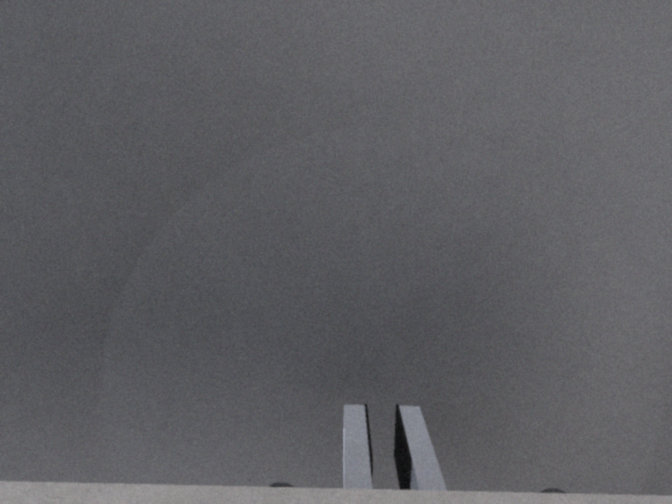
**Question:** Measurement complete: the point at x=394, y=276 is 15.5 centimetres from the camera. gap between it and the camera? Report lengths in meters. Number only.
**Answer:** 0.155

